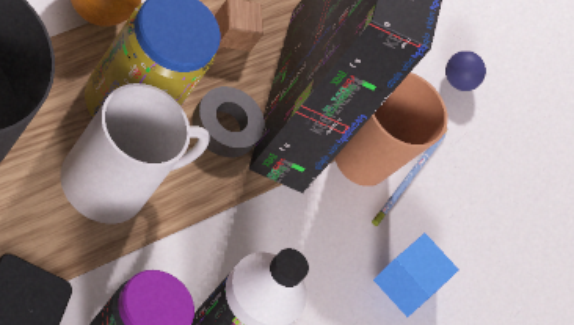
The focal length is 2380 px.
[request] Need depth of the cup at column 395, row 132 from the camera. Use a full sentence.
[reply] Relative to the camera, the cup at column 395, row 132 sits at a depth of 2.25 m.
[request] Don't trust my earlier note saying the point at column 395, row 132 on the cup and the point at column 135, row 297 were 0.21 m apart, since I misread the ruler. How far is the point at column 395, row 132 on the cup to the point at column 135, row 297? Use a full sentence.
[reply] The 3D distance between the point at column 395, row 132 on the cup and the point at column 135, row 297 comes to 0.39 m.
